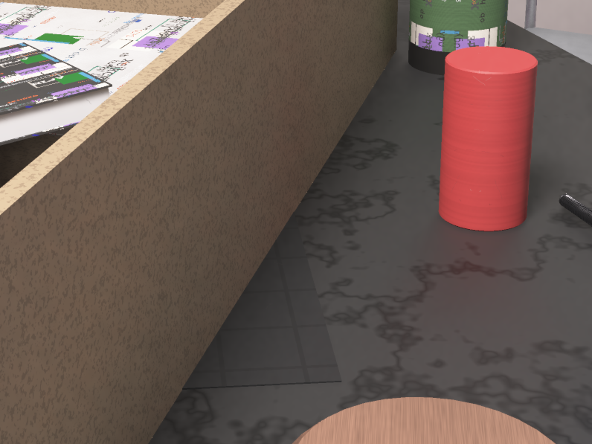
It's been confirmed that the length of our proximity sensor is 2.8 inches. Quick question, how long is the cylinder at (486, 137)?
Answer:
3.2 inches
